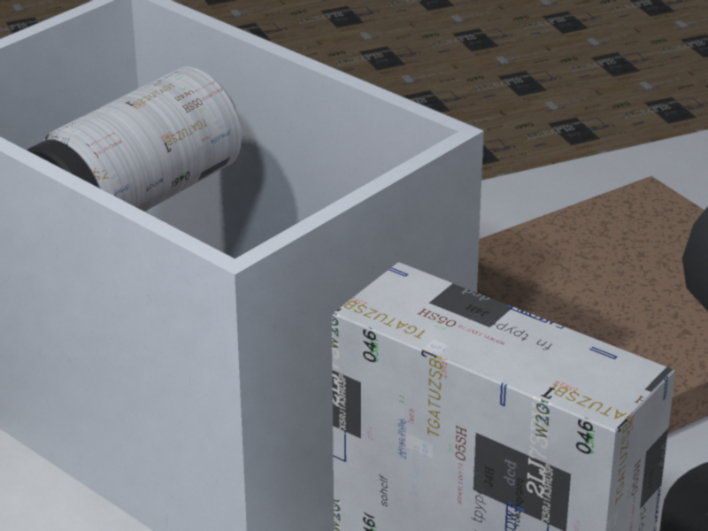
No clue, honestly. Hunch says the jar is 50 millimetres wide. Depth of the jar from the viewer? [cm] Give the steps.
Real span ≈ 6.6 cm
Endpoints: (116, 99), (166, 199)
Span in the image = √((166 − 116)² + (199 − 99)²) = 112 px
Focal length ≈ 1800 px
Distance = focal length × real span ÷ span in the image = 1800 × 6.6 ÷ 112 = 106.1 cm
